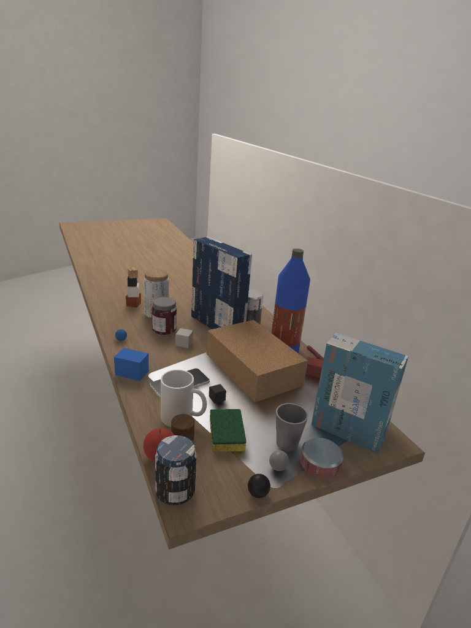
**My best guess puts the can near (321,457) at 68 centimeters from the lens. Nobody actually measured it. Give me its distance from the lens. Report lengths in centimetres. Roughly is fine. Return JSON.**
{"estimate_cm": 89}

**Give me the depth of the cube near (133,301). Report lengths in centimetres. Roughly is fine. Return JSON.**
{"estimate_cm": 150}

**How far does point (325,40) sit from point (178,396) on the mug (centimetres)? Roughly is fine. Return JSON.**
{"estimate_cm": 358}

